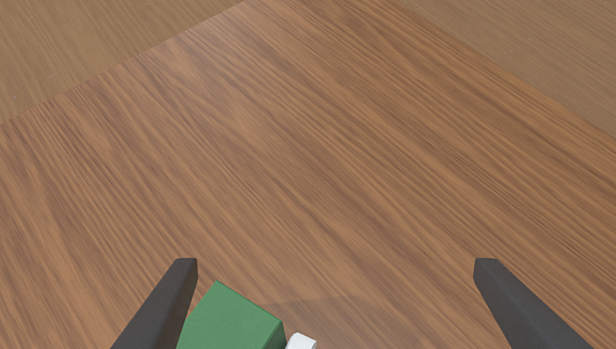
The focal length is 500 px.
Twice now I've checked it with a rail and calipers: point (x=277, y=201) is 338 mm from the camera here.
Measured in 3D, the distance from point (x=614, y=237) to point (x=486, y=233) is 80 mm.
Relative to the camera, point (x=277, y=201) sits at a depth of 338 mm.
